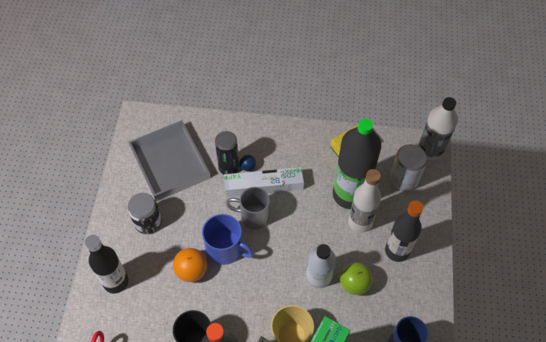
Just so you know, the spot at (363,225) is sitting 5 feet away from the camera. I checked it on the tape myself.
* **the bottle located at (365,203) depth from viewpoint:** 5 feet
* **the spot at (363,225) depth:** 5 feet
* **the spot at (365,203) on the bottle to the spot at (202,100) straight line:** 5 feet
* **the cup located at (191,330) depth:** 5 feet
